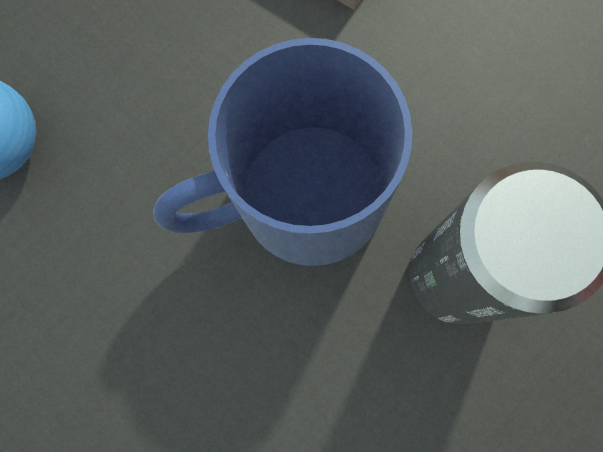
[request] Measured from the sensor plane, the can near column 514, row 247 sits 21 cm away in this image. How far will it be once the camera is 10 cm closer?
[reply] 11 cm
